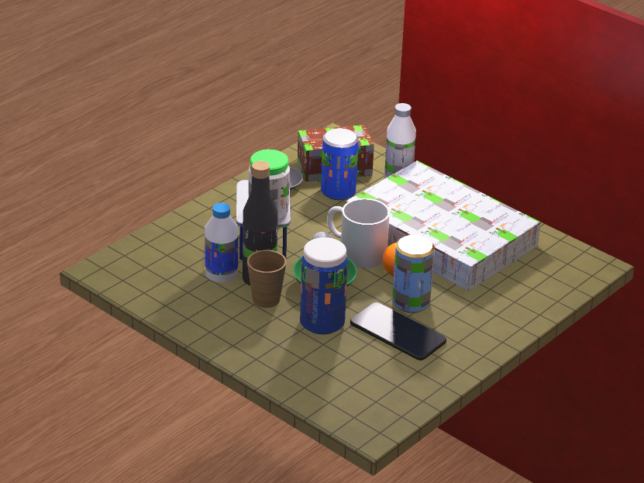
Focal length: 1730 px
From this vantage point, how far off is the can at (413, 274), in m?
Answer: about 2.91 m
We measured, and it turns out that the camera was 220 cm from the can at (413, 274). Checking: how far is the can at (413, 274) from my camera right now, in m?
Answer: 2.2 m
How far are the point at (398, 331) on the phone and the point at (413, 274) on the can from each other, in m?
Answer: about 0.08 m
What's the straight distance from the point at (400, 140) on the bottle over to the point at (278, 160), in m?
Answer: about 0.25 m
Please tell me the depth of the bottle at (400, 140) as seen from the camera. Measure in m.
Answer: about 2.44 m
